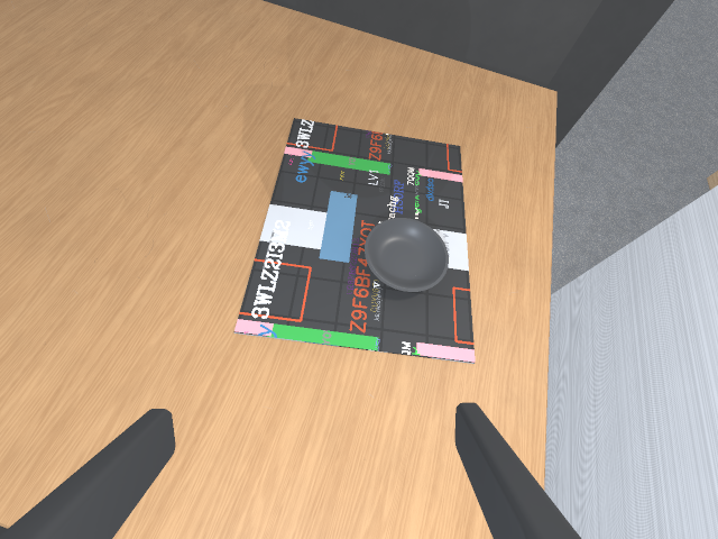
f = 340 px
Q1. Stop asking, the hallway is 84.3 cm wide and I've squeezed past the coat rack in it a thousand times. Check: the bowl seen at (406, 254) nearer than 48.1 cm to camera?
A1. Yep.

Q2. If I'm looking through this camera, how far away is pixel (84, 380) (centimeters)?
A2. 27.7 cm.

